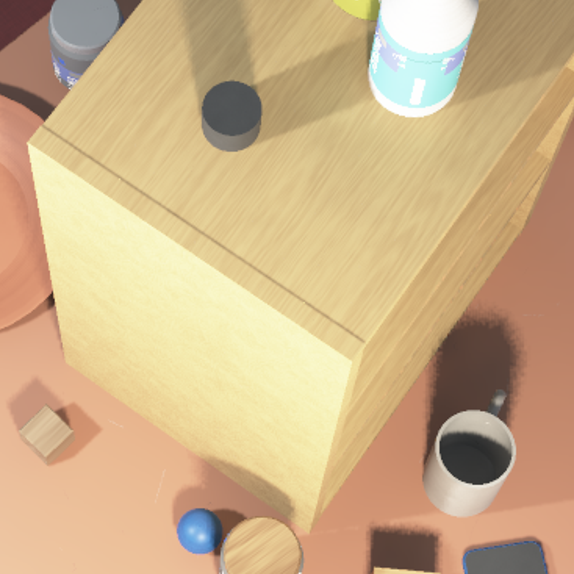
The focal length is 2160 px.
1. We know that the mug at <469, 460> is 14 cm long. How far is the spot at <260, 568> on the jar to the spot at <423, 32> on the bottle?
Straight line: 68 cm.
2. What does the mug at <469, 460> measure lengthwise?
Based on your figure, 14 cm.
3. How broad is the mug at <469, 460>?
8 cm wide.
